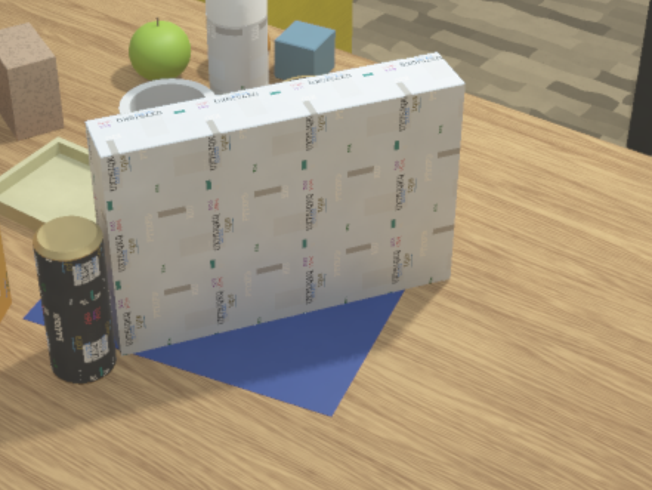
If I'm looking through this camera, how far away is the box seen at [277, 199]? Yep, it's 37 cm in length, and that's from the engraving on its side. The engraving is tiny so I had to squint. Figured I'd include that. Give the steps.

Physical size = 37.0 cm (as stated)
Opposite edges: (104, 238), (457, 169)
Size in the image = sqrt((457 - 104)**2 + (238 - 169)**2) = 360 px
Focal length ~ 1370 px
Distance from the camera = focal length * physical size / size in the image = 1370 * 37.0 / 360 = 140.8 cm
